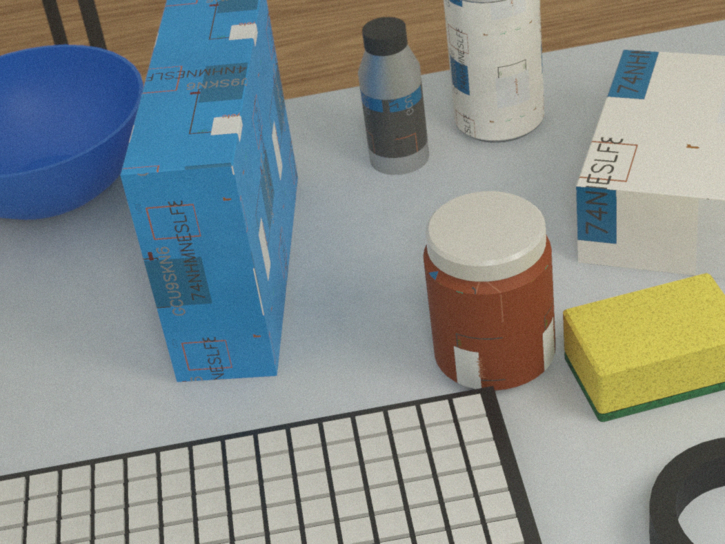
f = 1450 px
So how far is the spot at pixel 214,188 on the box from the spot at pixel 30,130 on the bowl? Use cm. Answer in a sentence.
The distance from the spot at pixel 214,188 on the box to the spot at pixel 30,130 on the bowl is 36.3 cm.

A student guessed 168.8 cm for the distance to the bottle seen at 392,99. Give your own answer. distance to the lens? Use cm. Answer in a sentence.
The bottle seen at 392,99 is at a depth of 100 cm.

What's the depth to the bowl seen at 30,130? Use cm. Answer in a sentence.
The range from the camera to the bowl seen at 30,130 is 111.5 cm.

